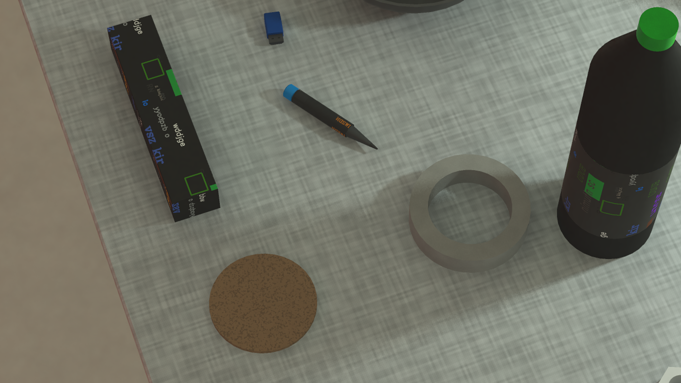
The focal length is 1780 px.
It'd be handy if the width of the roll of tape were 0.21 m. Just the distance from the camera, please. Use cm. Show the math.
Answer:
True span ~ 10.7 cm
Endpoints: (410, 201), (527, 225)
Apparent span = sqrt((527 - 410)**2 + (225 - 201)**2) = 119 px
Distance = focal length * true span / apparent span = 1780 * 10.7 / 119 = 160.1 cm
